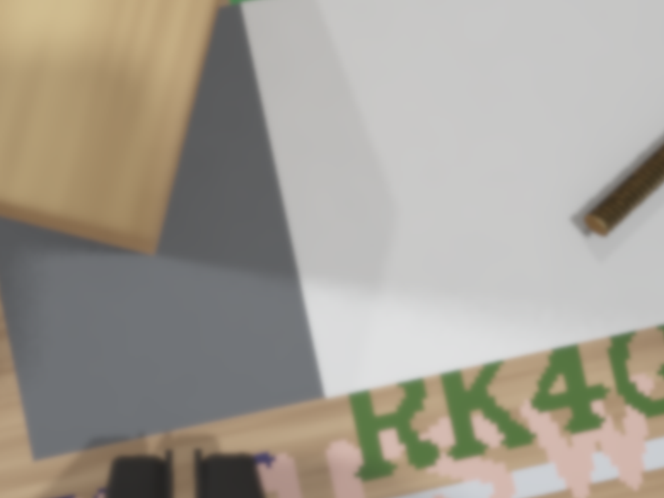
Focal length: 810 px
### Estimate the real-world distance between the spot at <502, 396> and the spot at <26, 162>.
Somewhere around 0.084m.

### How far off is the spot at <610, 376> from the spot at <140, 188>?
Around 0.089m.

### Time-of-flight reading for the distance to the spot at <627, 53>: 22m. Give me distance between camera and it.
Roughly 0.123m. The 22m figure must have the wrong number or unit.

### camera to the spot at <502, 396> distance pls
I'd say 0.117m.

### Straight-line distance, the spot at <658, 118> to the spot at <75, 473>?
Estimated: 0.094m.

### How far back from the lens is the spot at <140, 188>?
Around 0.05m.

